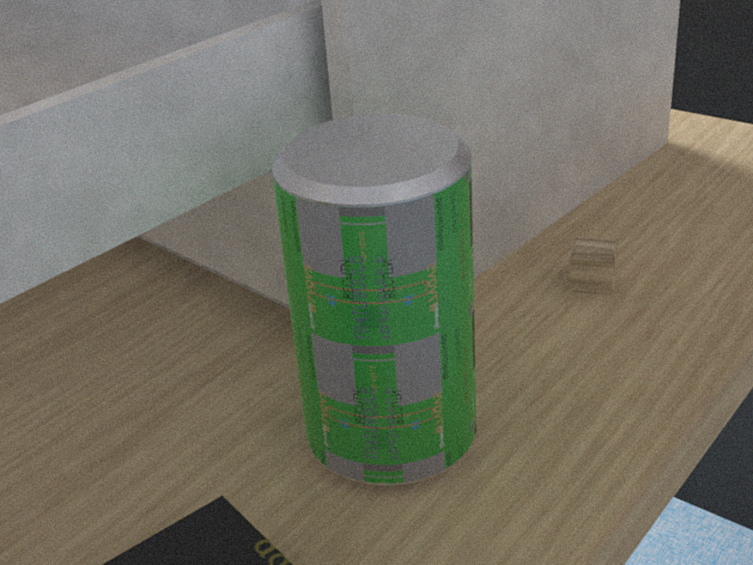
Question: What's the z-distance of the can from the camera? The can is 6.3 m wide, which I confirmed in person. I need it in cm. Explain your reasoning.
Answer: 6.3 m can't be right, so I'll go by the picture.
Actual size ~ 6.3 cm
Edge pixels: (289, 303), (473, 296)
Size in pixels = sqrt((473 - 289)**2 + (303 - 296)**2) = 184 px
Focal length ~ 1000 px
Distance = focal length * actual size / size in pixels = 1000 * 6.3 / 184 = 34.2 cm
